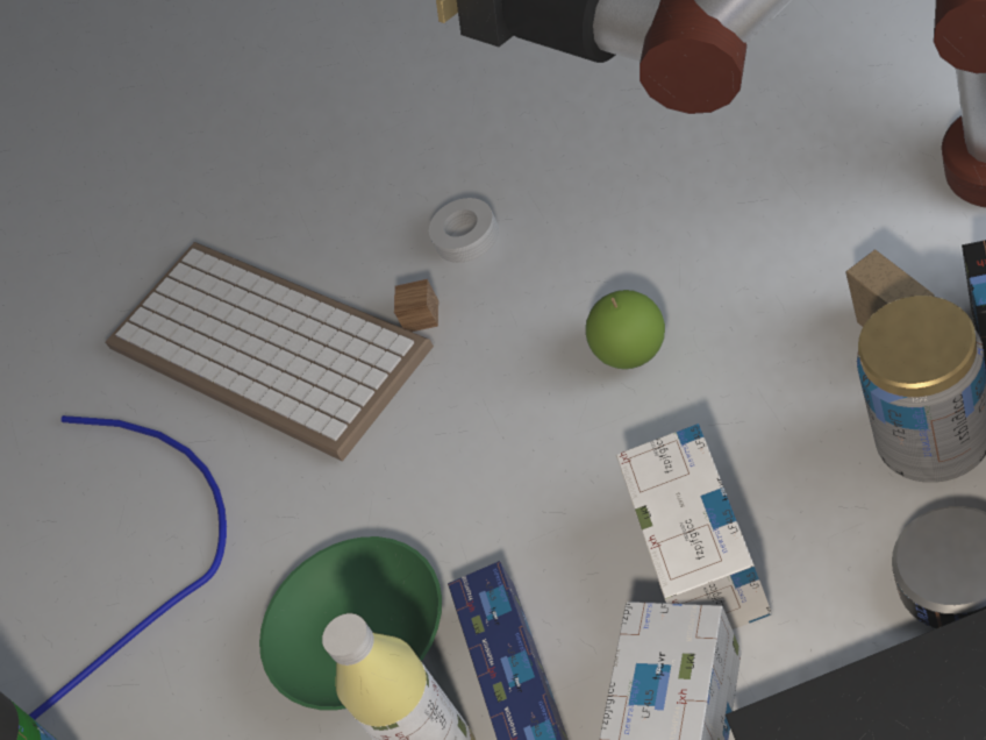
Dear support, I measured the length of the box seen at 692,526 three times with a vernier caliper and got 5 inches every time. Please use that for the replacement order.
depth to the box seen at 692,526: 44 inches
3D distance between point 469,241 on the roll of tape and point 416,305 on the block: 3 inches
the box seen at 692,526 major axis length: 5 inches
